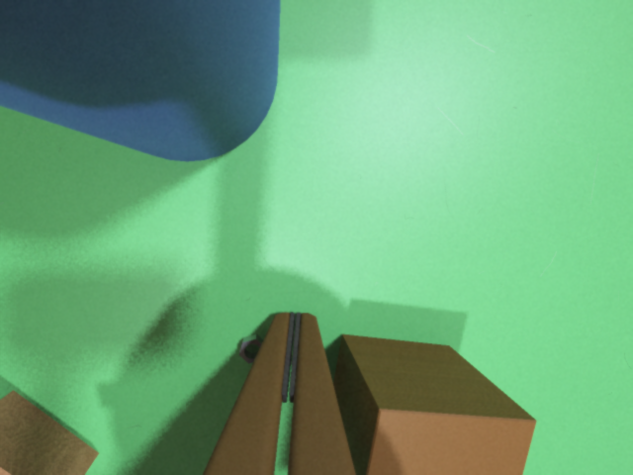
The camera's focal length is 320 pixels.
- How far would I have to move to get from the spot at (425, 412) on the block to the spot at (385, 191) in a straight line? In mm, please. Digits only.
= 82
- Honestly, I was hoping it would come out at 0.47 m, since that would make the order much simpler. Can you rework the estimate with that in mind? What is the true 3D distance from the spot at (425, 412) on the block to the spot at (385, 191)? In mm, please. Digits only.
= 82
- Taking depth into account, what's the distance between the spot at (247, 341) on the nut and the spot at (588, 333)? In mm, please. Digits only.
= 165
